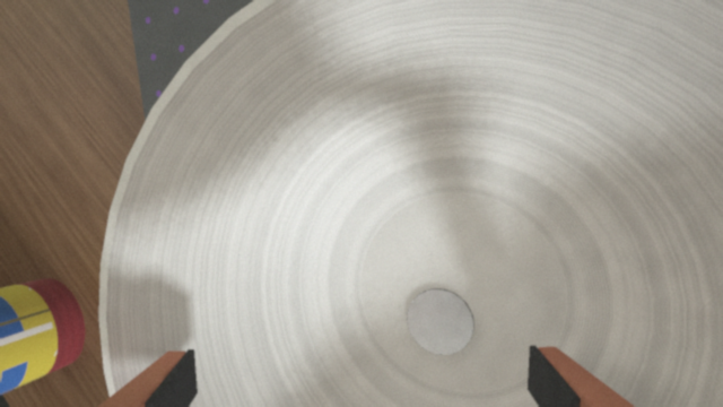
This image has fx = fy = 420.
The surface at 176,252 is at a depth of 13.7 cm.
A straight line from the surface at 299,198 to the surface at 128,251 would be 5.9 cm long.
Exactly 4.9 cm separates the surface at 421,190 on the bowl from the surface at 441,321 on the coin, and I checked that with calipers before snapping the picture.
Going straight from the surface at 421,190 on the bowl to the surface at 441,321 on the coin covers 4.9 cm.
